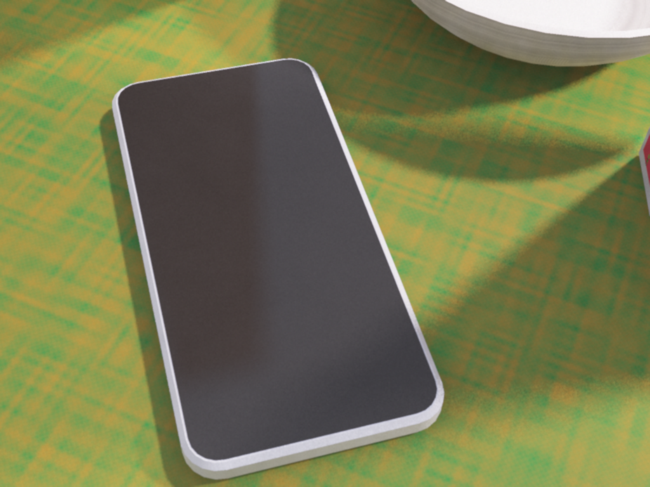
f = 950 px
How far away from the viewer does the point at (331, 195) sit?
11.5 inches
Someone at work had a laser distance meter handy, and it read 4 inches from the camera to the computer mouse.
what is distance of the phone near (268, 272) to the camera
10.7 inches
